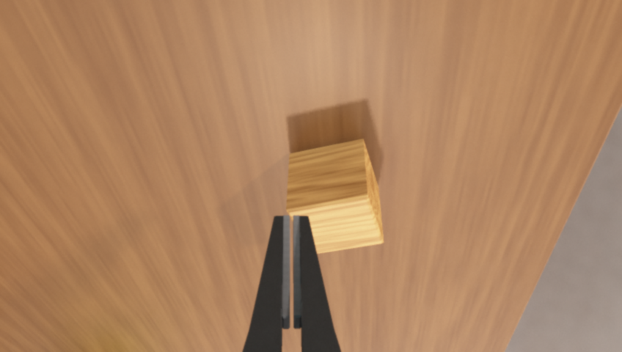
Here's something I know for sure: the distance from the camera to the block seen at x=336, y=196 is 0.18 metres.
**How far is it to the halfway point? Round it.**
It works out to 0.09 metres.

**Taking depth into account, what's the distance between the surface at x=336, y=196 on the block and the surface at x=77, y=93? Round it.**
0.1 metres

